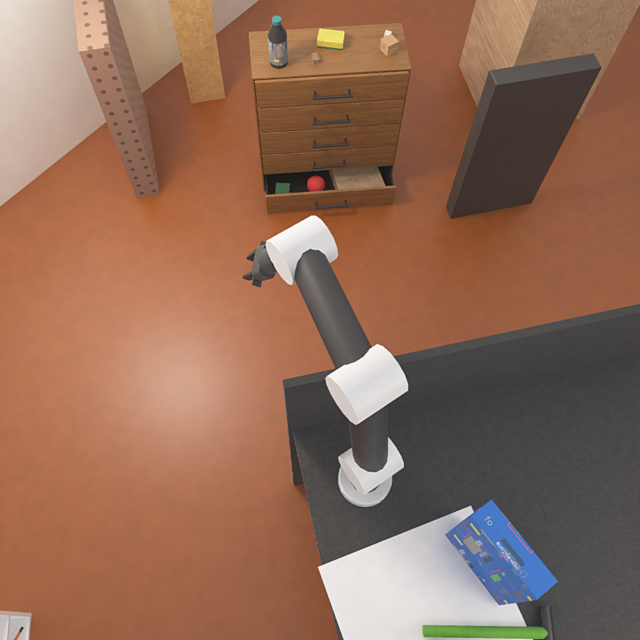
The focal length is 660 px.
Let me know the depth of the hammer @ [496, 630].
Depth: 146.5 cm.

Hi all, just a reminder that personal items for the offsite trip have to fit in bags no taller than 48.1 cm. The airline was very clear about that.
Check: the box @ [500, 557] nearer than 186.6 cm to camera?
yes

